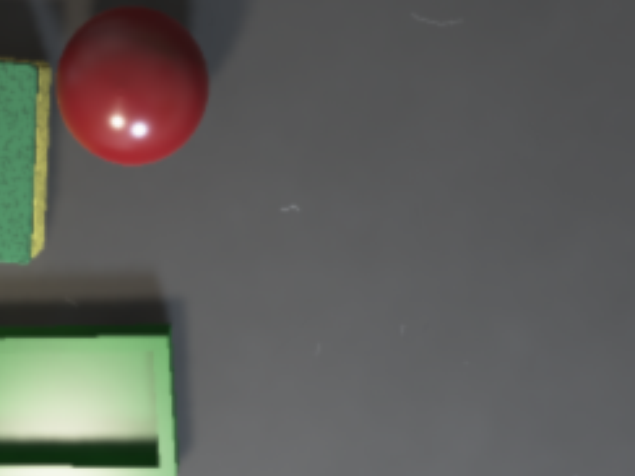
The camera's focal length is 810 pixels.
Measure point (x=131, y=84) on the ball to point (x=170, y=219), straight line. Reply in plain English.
Between point (x=131, y=84) on the ball and point (x=170, y=219), the distance is 96 millimeters.
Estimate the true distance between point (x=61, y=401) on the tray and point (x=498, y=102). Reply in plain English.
Taking depth into account, point (x=61, y=401) on the tray and point (x=498, y=102) are 260 millimeters apart.
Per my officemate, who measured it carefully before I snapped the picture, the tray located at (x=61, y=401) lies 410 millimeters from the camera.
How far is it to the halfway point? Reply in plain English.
It works out to 205 millimeters.
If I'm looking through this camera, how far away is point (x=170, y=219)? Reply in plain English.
Point (x=170, y=219) sits 395 millimeters from the camera.
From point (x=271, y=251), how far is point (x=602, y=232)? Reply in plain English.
Going straight from point (x=271, y=251) to point (x=602, y=232) covers 151 millimeters.
